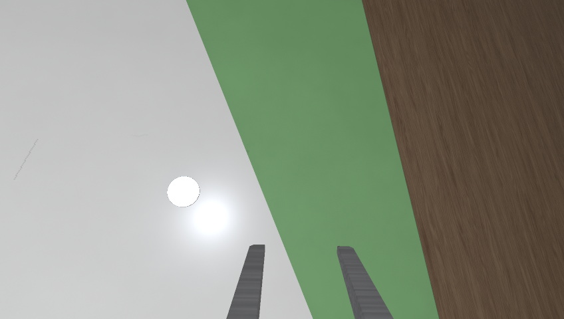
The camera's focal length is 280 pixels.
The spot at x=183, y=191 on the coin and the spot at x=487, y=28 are 186.3cm apart.
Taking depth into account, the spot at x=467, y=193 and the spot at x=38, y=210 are 141.8cm apart.
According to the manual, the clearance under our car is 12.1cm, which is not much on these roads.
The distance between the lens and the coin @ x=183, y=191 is 18.6cm.
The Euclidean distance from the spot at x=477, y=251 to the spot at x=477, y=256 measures 2.1cm.
